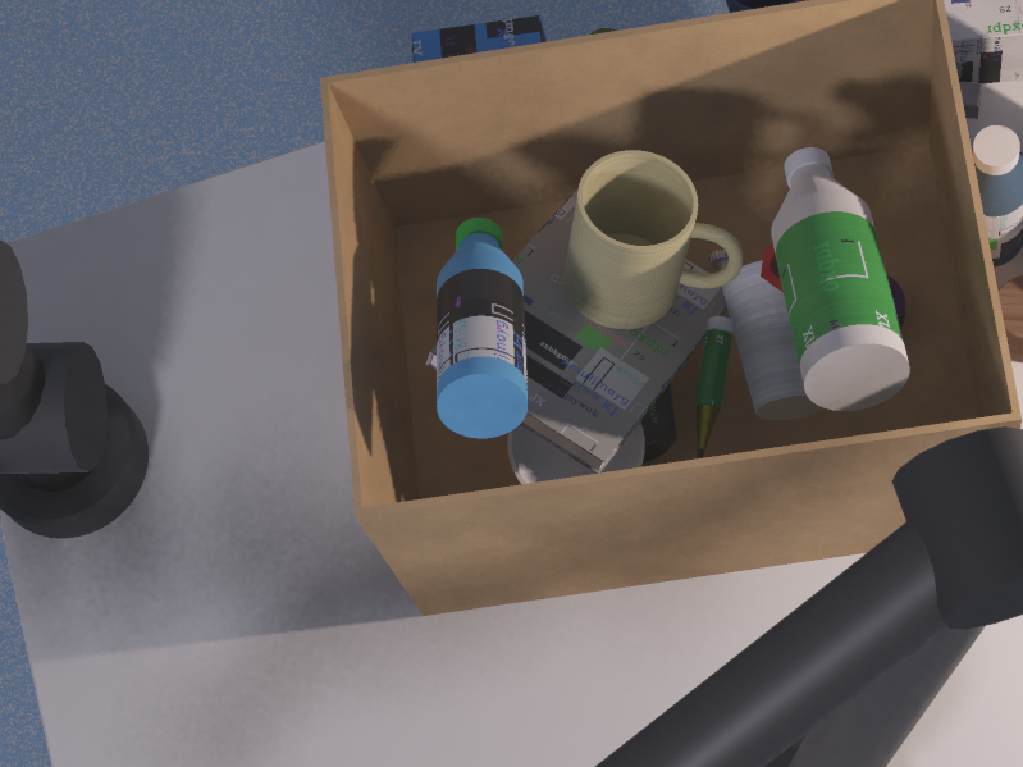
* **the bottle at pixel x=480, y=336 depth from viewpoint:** 1.43 m
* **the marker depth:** 1.55 m
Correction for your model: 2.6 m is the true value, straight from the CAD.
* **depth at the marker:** 2.6 m
